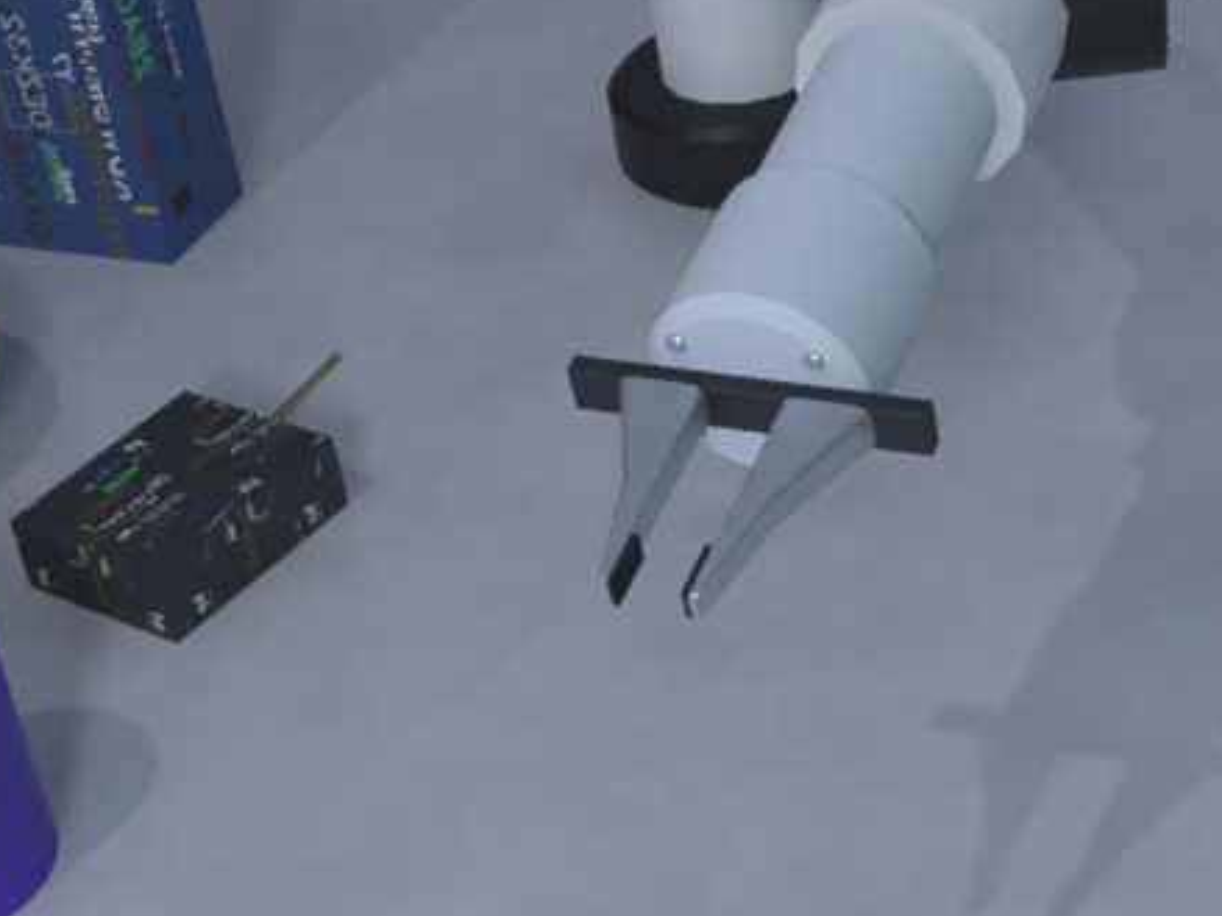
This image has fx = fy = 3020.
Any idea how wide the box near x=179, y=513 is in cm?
around 9 centimeters
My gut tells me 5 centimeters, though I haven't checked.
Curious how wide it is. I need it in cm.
around 9 centimeters
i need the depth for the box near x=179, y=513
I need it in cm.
around 96 centimeters
